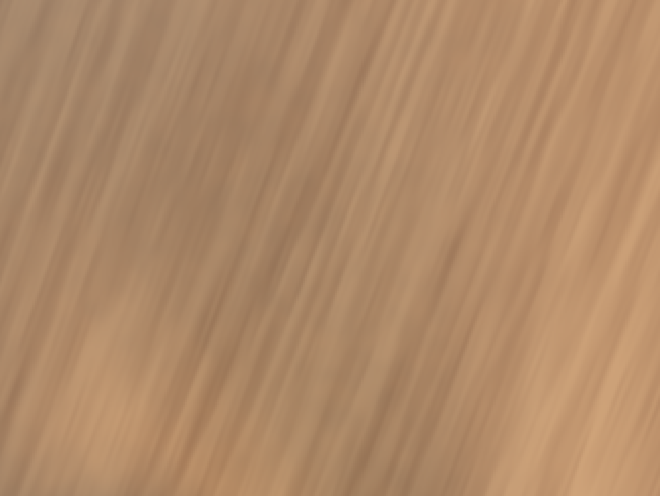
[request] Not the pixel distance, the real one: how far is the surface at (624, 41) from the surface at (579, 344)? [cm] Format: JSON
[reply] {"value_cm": 4.2}
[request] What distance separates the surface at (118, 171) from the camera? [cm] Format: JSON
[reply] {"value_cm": 14.3}
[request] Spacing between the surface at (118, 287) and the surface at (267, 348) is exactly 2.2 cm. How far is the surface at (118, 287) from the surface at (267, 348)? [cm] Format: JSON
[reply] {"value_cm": 2.2}
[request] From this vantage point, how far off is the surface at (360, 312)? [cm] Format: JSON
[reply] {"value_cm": 14.2}
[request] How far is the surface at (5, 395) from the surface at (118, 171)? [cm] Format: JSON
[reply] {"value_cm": 3.5}
